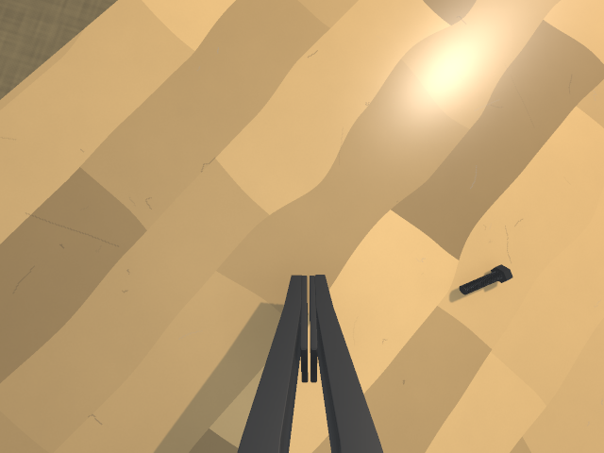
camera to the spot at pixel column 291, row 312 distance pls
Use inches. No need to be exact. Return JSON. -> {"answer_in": 4}
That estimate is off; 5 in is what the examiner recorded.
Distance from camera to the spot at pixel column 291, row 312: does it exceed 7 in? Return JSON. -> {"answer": false}
